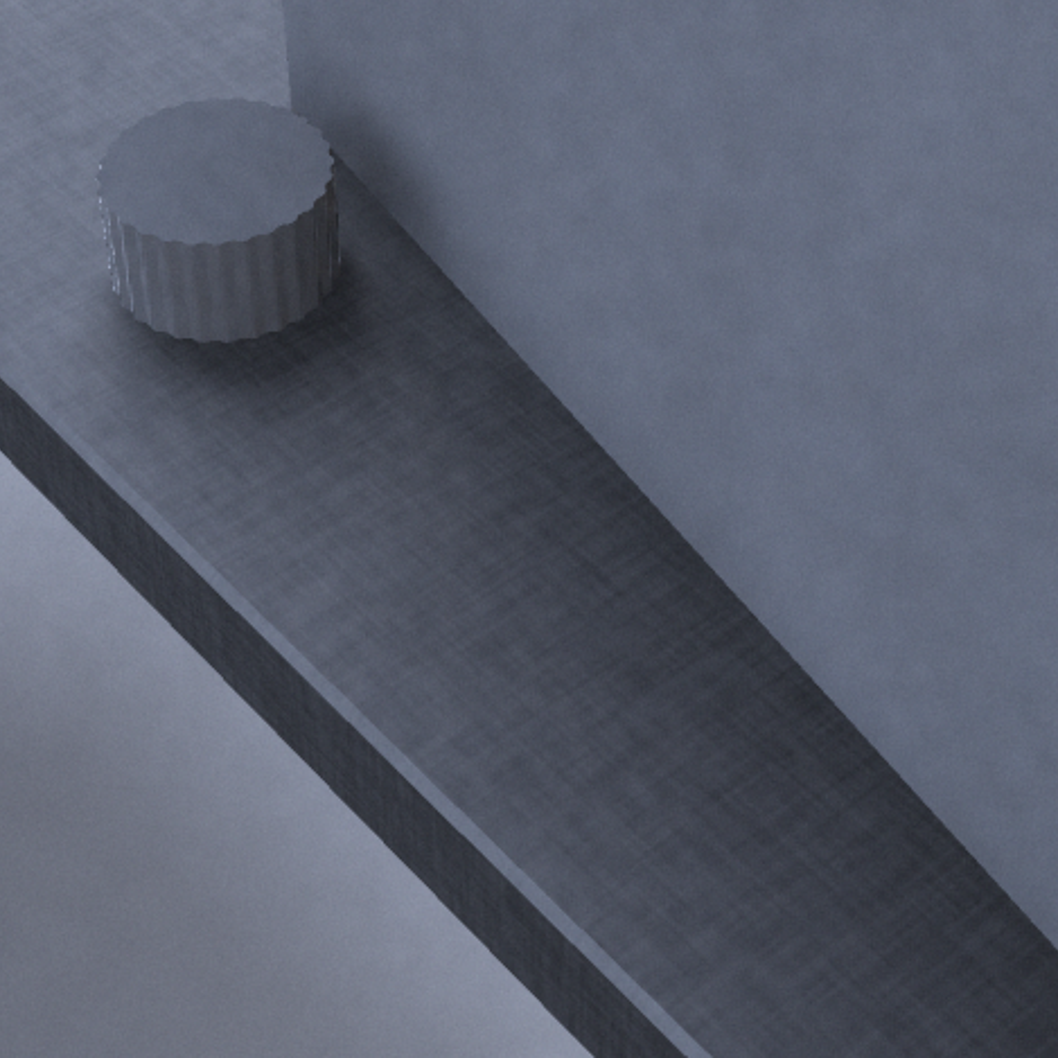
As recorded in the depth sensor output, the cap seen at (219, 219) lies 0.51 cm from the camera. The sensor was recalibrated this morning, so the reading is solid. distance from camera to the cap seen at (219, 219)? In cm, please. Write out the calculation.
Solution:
0.51 cm can't be right, so I'll go by the picture.
Actual size ≈ 4.5 cm
Edge pixels: (107, 237), (335, 202)
Size in the image = sqrt((335 - 107)^2 + (237 - 202)^2) = 231 px
Focal length ≈ 2570 px
Depth = focal length * actual size / size in the image = 2570 * 4.5 / 231 = 50.1 cm
